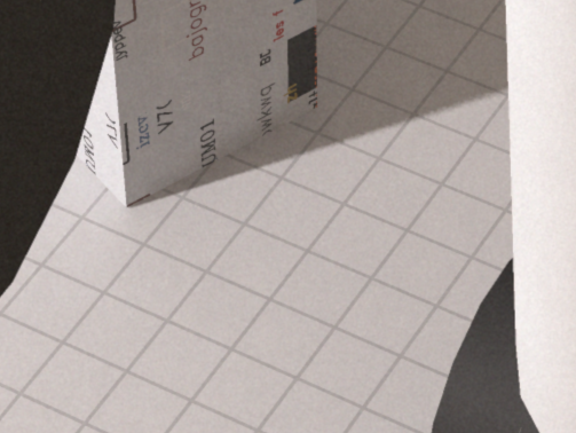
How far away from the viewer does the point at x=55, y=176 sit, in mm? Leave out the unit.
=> 427
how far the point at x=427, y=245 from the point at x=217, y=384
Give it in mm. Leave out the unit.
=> 108
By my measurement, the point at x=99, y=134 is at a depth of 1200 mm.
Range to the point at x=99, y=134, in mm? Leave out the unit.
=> 1200
